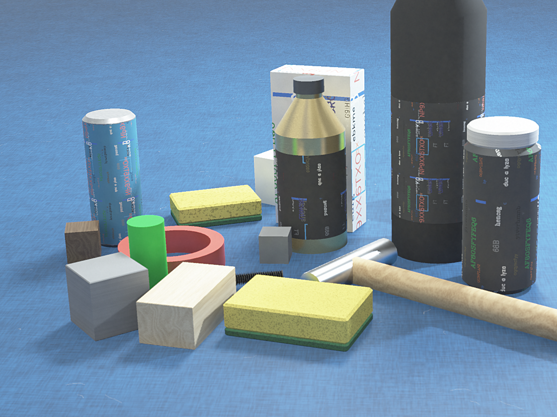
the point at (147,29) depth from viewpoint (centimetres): 251.5
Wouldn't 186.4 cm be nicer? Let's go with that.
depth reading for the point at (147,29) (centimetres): 251.5
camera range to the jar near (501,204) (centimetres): 93.6
